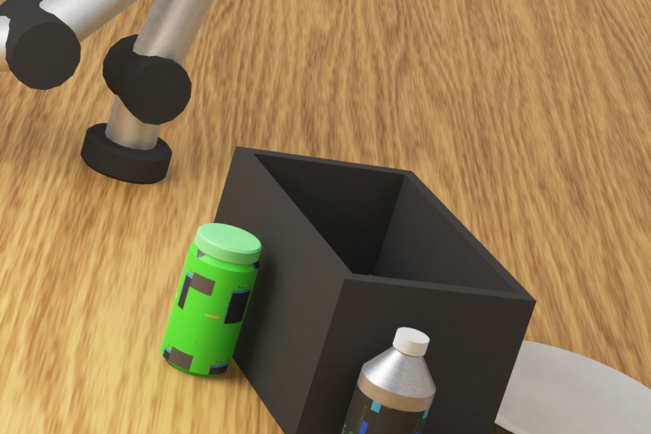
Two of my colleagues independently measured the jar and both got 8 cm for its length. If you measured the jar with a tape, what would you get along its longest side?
8 cm.
